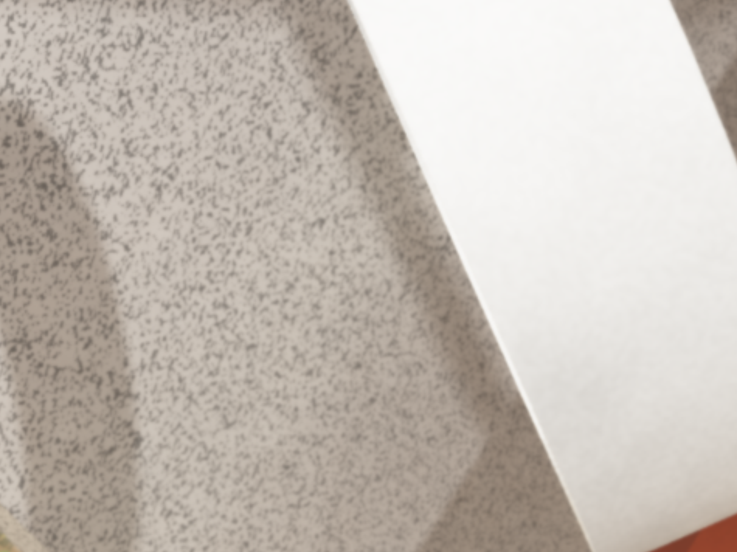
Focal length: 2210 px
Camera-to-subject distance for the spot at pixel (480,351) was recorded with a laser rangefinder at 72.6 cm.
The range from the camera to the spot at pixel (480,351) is 72.6 cm.
